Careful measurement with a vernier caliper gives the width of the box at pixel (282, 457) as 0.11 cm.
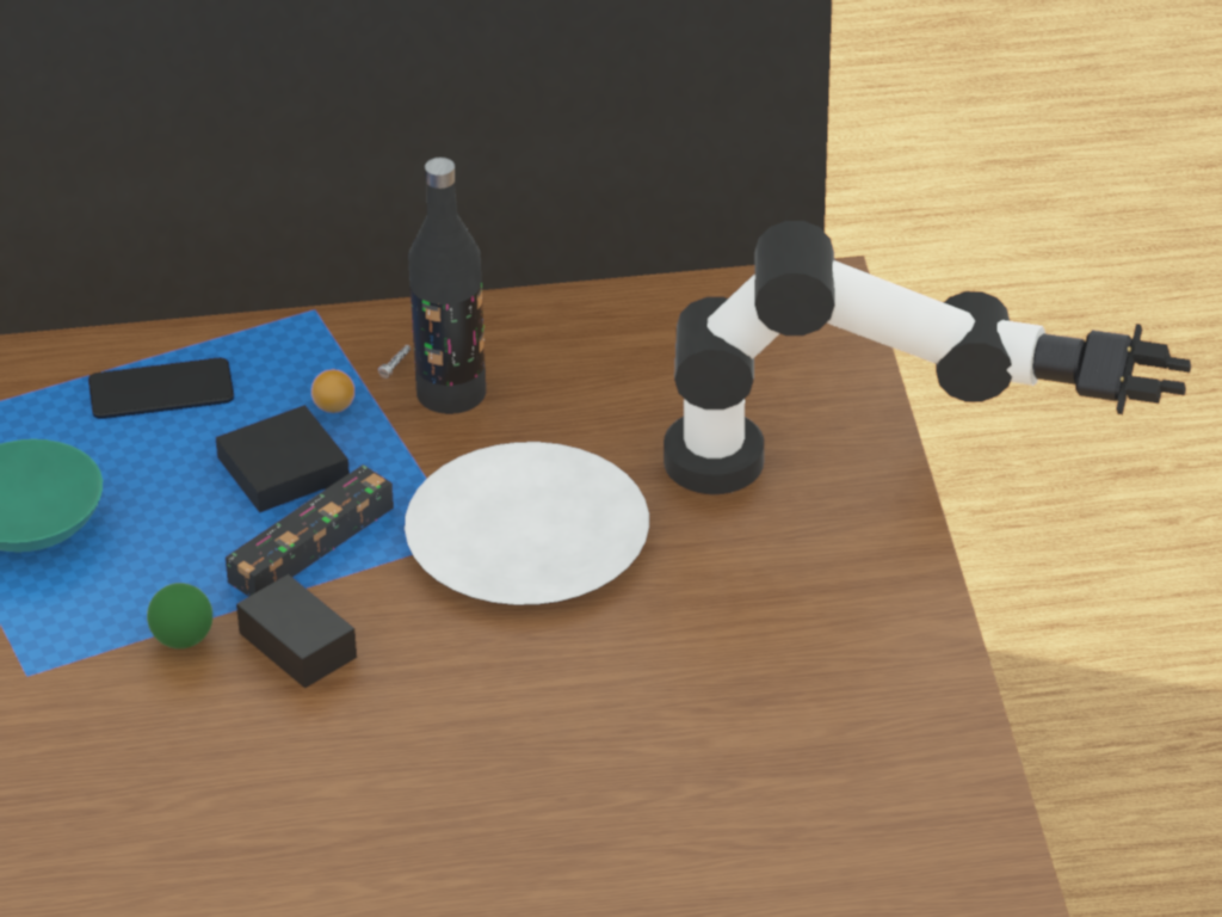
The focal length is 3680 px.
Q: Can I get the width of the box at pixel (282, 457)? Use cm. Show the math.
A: 0.11 cm can't be right, so I'll go by the picture.
Distance from the camera ≈ 387.5 cm
Endpoints: (232, 476), (332, 440)
Size in the image = √((332 - 232)² + (476 - 440)²) = 106 px
True size = distance from the camera × size in the image / focal length = 387.5 × 106 / 3680 = 11.2 cm
